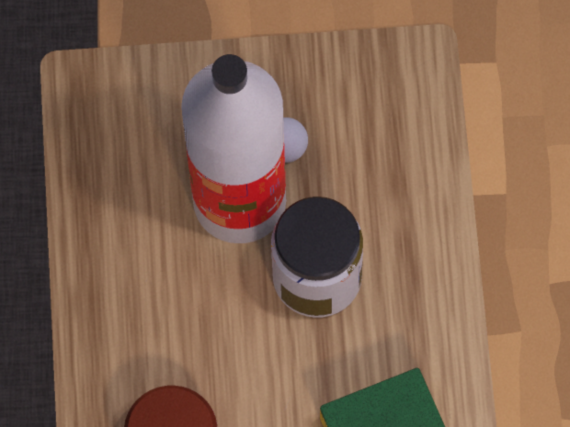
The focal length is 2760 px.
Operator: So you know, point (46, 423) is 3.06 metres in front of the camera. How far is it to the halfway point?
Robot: That comes to 1.53 metres.
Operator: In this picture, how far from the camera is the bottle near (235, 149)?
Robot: The bottle near (235, 149) sits 2.11 metres from the camera.
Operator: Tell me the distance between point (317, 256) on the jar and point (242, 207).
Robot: The vector from point (317, 256) on the jar to point (242, 207) has a length of 0.08 metres.
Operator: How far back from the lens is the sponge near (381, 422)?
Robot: The depth at the sponge near (381, 422) is 2.21 metres.
